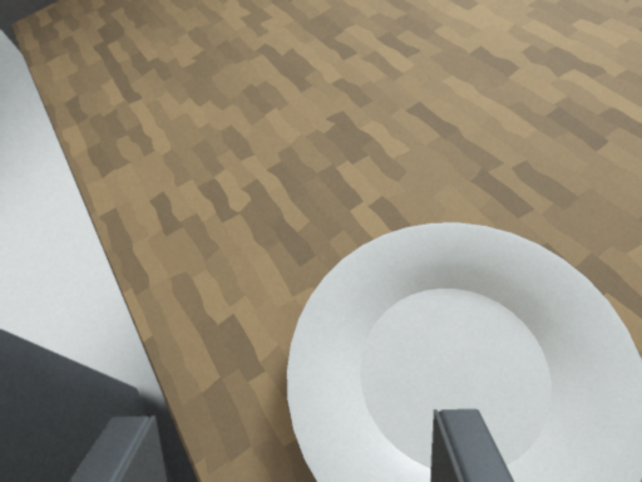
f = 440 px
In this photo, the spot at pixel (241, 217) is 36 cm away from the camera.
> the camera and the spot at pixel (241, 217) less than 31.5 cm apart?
no
